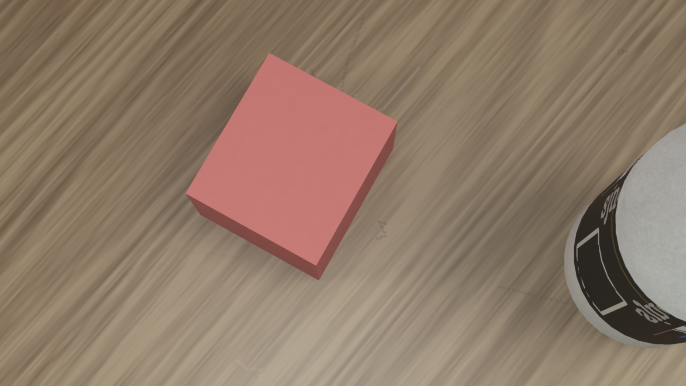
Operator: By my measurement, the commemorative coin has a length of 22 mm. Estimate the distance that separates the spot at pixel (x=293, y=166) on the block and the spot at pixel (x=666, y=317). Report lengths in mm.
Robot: 103 mm
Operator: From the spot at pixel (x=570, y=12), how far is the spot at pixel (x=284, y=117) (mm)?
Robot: 99 mm
